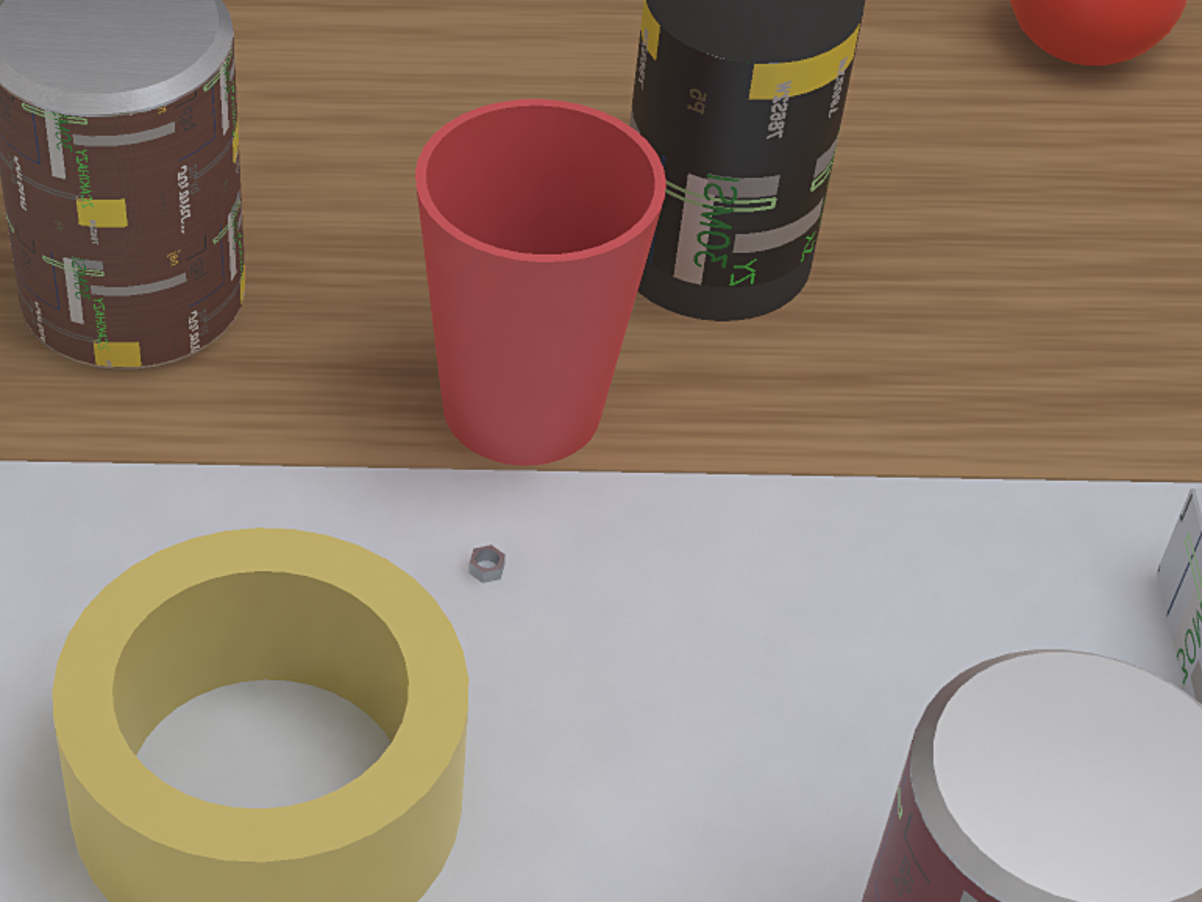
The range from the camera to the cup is 64 cm.
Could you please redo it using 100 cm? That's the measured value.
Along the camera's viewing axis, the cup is 100 cm out.
